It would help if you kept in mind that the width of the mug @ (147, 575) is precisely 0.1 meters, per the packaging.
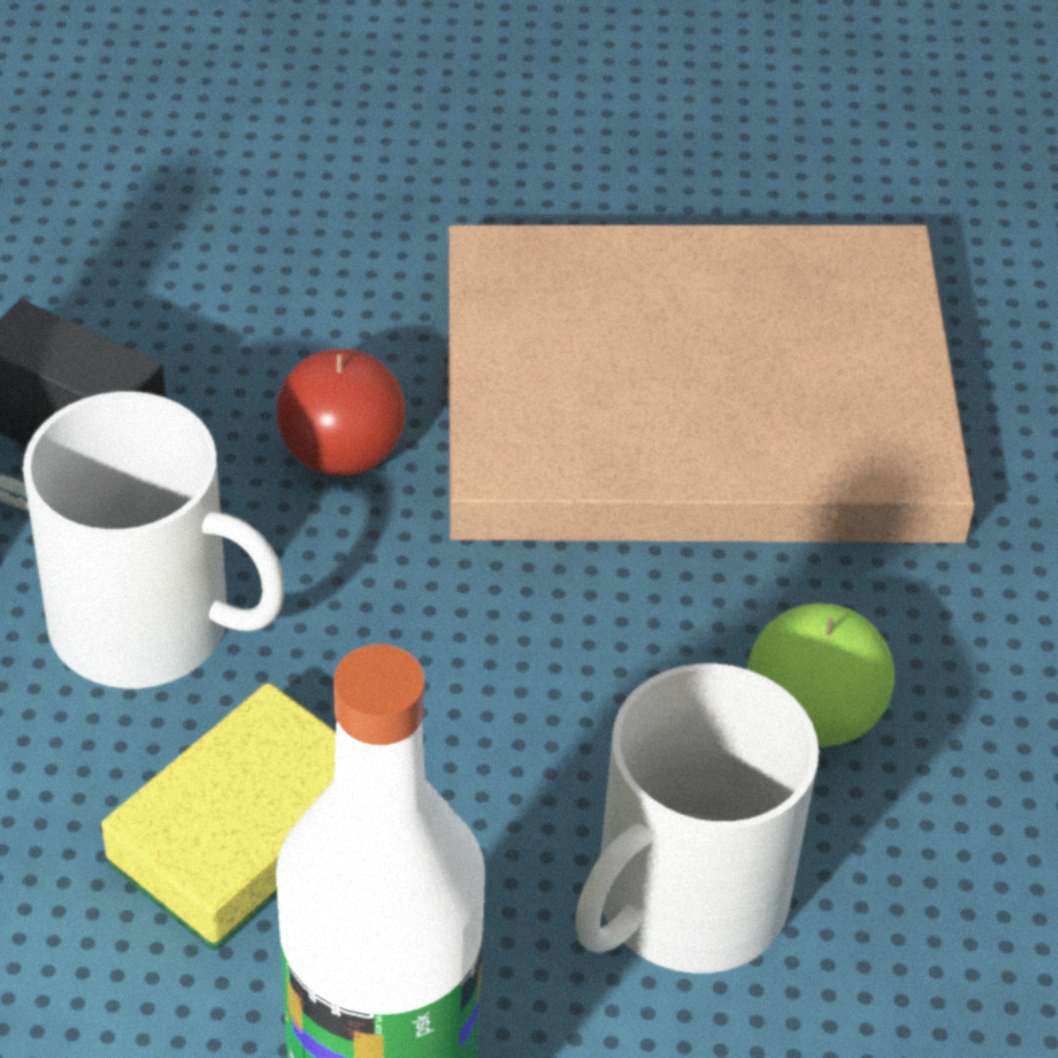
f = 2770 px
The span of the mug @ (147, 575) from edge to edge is 0.1 meters.
